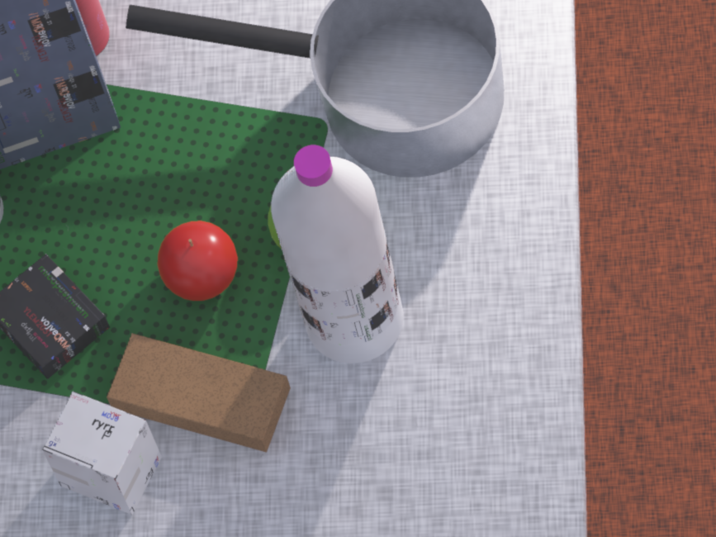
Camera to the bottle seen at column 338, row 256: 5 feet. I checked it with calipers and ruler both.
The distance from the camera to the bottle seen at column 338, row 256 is 5 feet.
